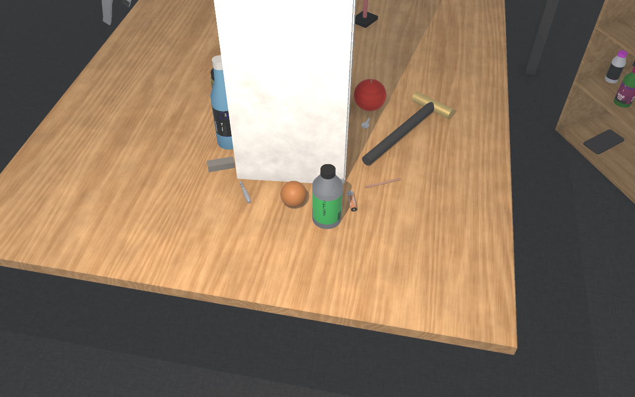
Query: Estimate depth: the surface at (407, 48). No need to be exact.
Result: 171 centimetres
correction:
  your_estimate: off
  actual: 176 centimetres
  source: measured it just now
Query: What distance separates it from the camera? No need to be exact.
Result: 176 centimetres
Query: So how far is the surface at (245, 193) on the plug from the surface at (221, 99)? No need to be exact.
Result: 22 centimetres
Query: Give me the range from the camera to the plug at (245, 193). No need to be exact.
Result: 134 centimetres
